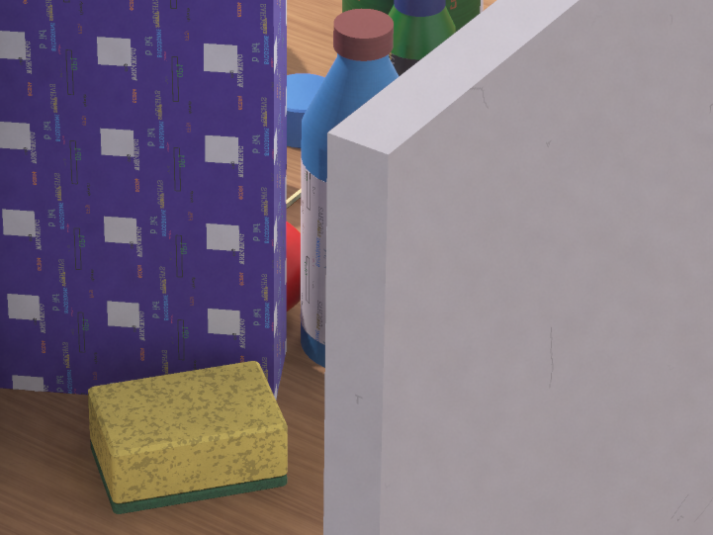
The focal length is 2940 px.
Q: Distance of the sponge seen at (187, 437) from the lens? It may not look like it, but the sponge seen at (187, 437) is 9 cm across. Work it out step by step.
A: True size = 9.0 cm (as stated)
Opposite edges: (178, 373), (199, 500)
Size in pixels = √((199 − 178)² + (500 − 373)²) = 129 px
Depth = focal length × true size / size in pixels = 2940 × 9.0 / 129 = 205.1 cm
